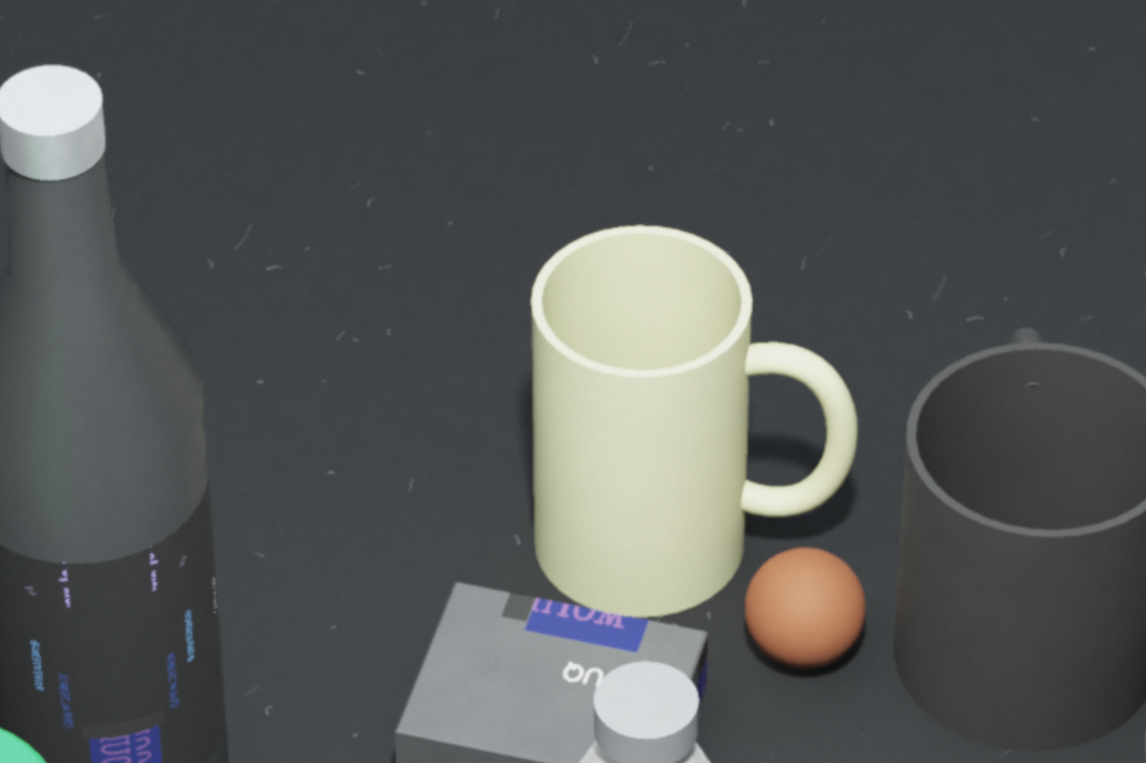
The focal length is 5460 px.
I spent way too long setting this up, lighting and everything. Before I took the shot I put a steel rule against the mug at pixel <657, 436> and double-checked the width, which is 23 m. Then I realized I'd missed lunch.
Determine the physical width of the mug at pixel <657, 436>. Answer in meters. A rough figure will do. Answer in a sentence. I think there's been a mix-up: it looks like 0.1 m, not 23 m.
